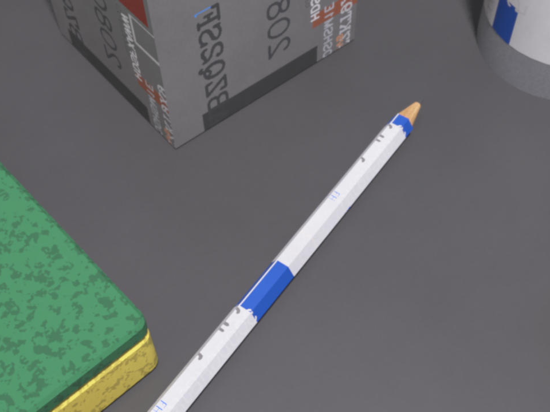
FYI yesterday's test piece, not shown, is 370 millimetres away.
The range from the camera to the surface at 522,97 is 270 millimetres.
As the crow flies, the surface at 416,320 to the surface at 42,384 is 99 millimetres.
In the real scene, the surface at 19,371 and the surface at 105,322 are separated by 22 millimetres, point to point.
